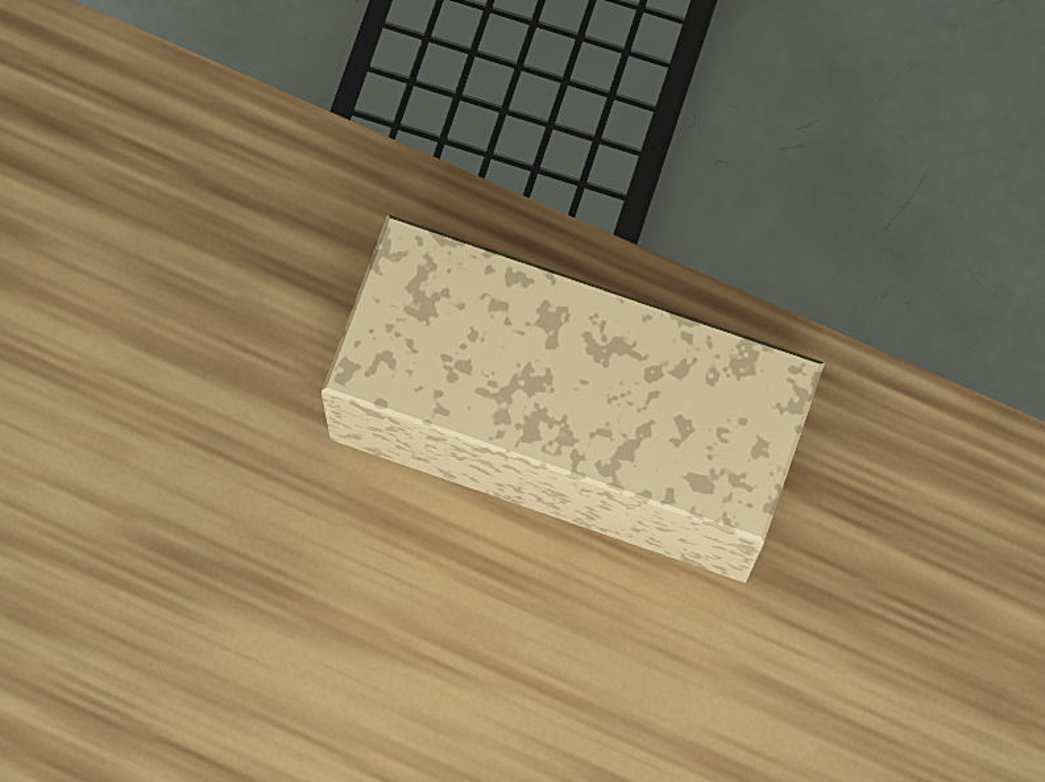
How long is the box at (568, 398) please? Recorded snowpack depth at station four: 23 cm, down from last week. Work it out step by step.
Distance from the camera ~ 58.3 cm
Opposite edges: (347, 323), (787, 473)
Size in pixels = sqrt((787 - 347)**2 + (473 - 323)**2) = 465 px
Focal length ~ 3220 px
Physical size = distance from the camera * size in pixels / focal length = 58.3 * 465 / 3220 = 8.4 cm
